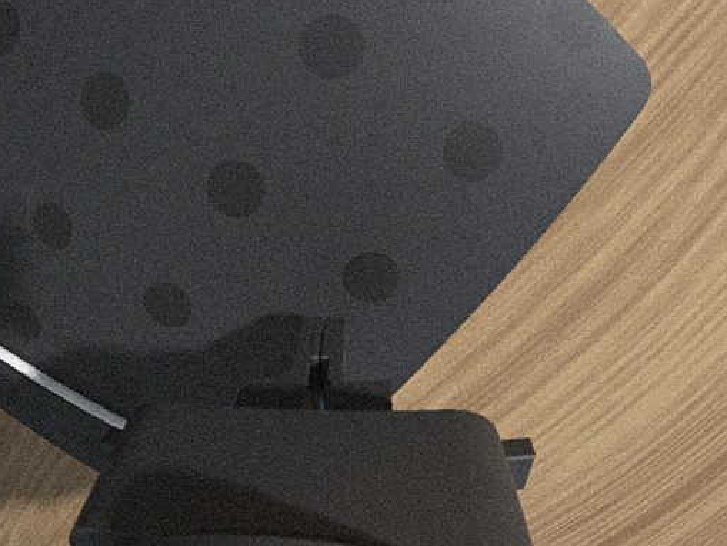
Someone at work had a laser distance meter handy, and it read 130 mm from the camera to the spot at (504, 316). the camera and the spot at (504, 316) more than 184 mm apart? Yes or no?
no

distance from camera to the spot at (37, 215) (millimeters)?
113 mm

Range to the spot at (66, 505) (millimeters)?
180 mm

